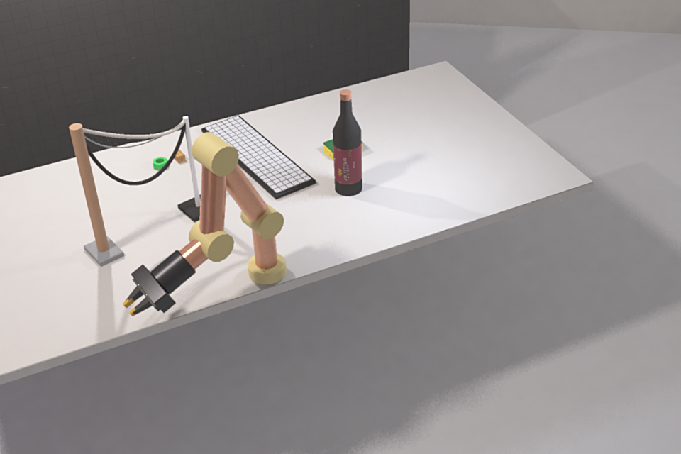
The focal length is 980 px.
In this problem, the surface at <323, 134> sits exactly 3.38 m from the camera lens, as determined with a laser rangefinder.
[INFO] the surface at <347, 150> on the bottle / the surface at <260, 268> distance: 0.48 m
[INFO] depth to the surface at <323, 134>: 3.38 m
